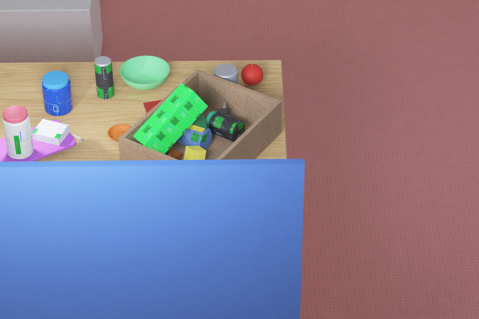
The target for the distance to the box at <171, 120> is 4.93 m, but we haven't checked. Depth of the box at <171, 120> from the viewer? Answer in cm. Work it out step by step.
True span ≈ 20.6 cm
Endpoints: (146, 147), (195, 93)
Span in pixels = √((195 - 146)² + (147 - 93)²) = 73 px
Focal length ≈ 1340 px
Distance = focal length × true span / span in pixels = 1340 × 20.6 / 73 = 378.1 cm
